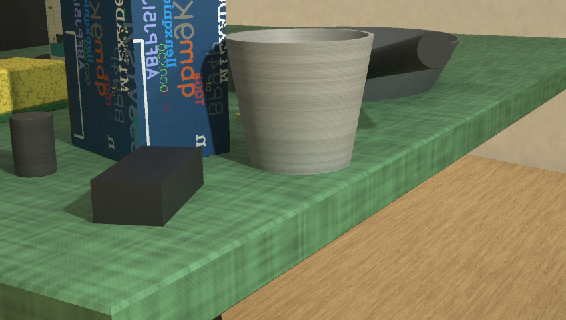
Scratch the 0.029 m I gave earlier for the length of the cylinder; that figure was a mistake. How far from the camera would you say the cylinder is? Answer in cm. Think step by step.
Real size ≈ 3.7 cm
Edges: (30, 112), (36, 176)
Apparent size = √((36 − 30)² + (176 − 112)²) = 64 px
Focal length ≈ 780 px
Depth = focal length × real size / apparent size = 780 × 3.7 / 64 = 45.1 cm
